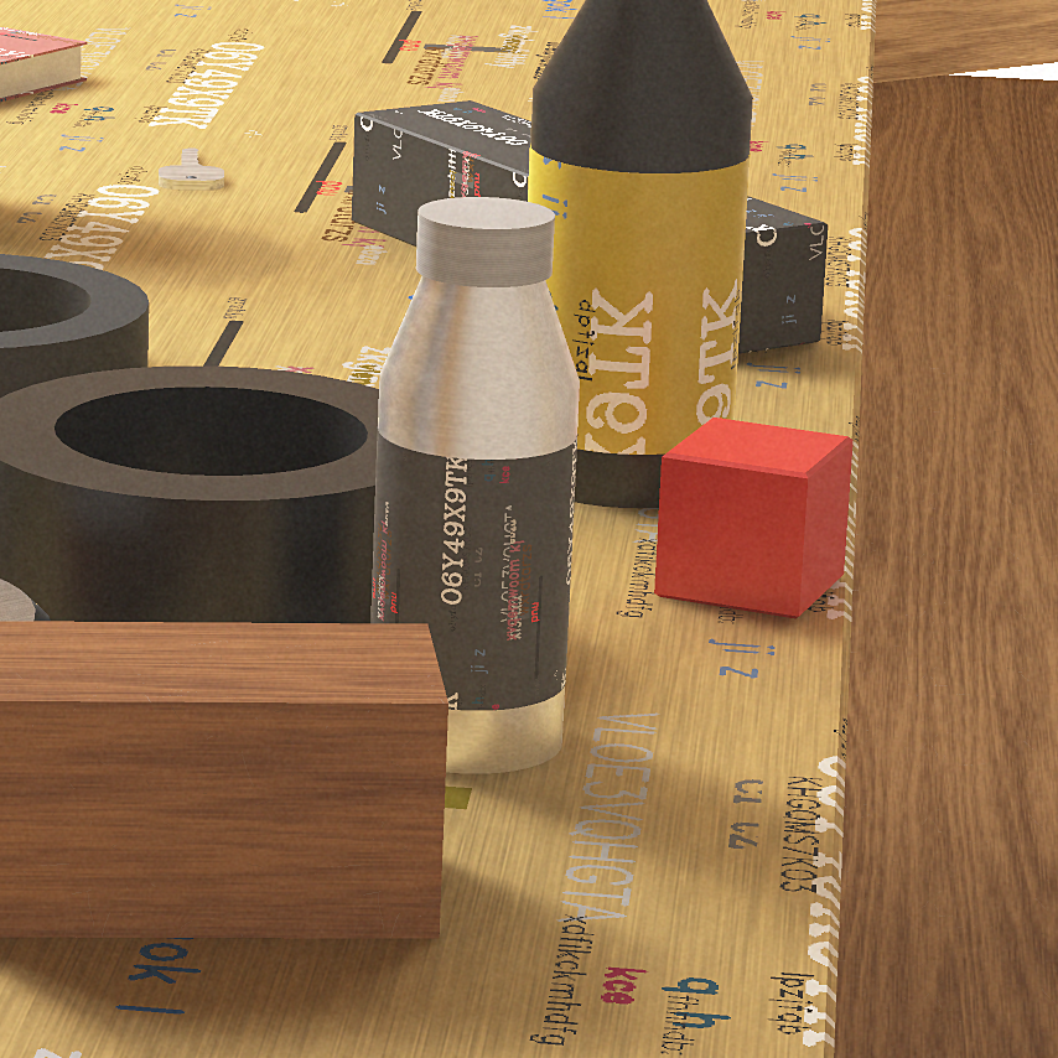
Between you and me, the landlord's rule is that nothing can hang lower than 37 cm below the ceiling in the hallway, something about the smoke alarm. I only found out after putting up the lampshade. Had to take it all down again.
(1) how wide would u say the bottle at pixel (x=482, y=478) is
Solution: approximately 4.4 cm
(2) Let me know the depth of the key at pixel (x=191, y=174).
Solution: approximately 150.3 cm
